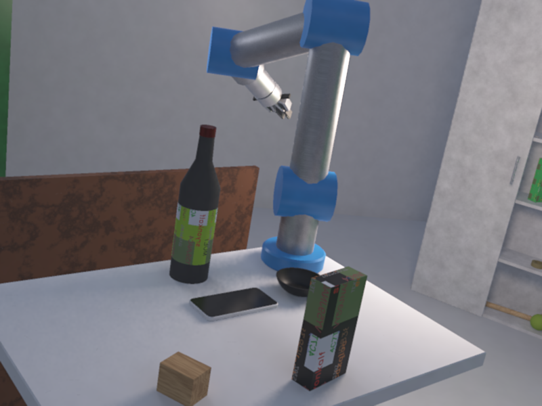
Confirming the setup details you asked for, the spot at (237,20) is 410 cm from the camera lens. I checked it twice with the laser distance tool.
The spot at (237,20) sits 410 cm from the camera.
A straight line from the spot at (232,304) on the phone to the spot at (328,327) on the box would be 31.9 cm long.
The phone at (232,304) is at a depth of 139.3 cm.
